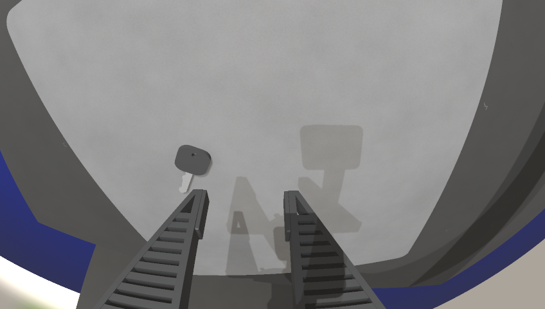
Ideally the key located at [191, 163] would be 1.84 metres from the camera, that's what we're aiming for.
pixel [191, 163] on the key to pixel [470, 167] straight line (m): 0.23
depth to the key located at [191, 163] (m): 0.17
